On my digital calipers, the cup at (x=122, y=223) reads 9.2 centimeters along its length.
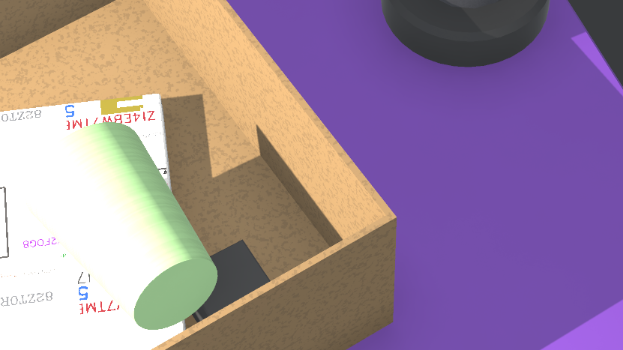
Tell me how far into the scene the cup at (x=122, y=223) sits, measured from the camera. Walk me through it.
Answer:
Physical size ≈ 9.2 cm, as given
Endpoints: (56, 143), (205, 300)
Size in pixels = √((205 − 56)² + (300 − 143)²) = 216 px
Focal length ≈ 1770 px
Depth = focal length × physical size / size in pixels = 1770 × 9.2 / 216 = 75.4 cm
